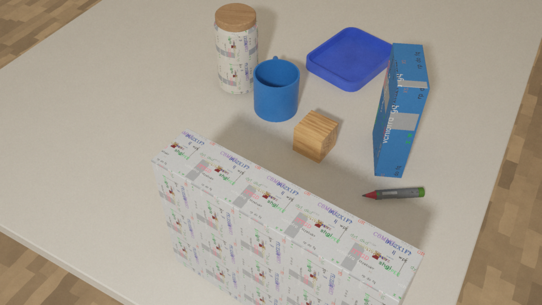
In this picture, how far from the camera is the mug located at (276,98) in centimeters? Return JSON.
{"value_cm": 83}

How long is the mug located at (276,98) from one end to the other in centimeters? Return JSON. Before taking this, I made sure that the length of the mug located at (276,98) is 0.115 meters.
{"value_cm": 11.5}

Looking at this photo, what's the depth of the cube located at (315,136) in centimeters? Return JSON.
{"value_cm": 78}

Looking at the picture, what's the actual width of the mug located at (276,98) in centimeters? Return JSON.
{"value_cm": 7.5}

